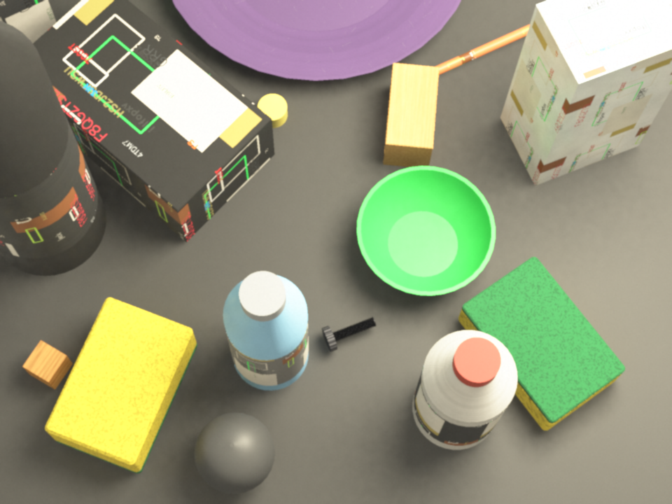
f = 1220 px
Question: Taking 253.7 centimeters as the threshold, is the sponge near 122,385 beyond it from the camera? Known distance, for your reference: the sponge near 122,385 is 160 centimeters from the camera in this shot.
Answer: No.

